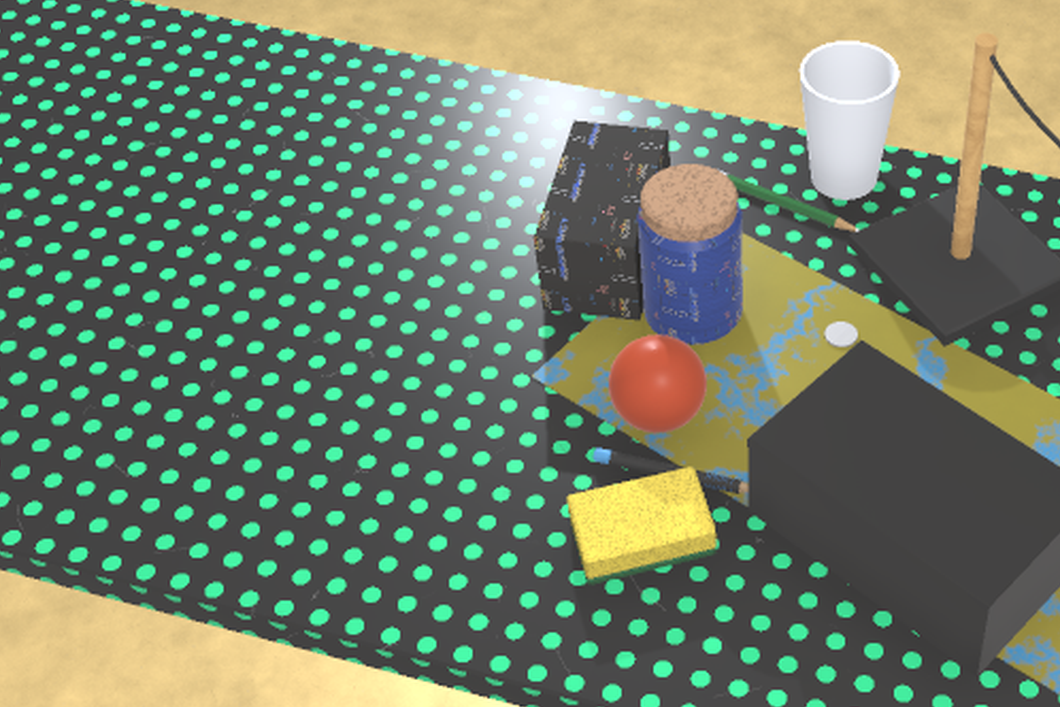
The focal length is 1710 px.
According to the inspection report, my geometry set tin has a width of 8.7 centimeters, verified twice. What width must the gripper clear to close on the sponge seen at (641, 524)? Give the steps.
Depth ≈ 110.1 cm
Edges: (632, 482), (653, 566)
Size in the image = sqrt((653 - 632)^2 + (566 - 482)^2) = 87 px
Physical size = depth * size in the image / focal length = 110.1 * 87 / 1710 = 5.6 cm
